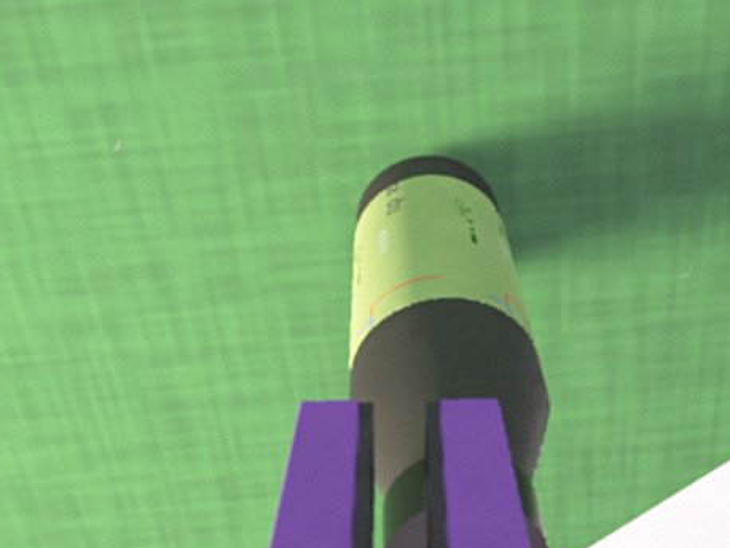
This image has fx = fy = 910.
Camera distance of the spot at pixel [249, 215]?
The depth of the spot at pixel [249, 215] is 28.2 cm.
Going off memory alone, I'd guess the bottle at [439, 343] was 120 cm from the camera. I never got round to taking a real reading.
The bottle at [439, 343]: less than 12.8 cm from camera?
no
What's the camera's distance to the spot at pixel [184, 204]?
In camera coordinates, the spot at pixel [184, 204] has a depth of 28 cm.
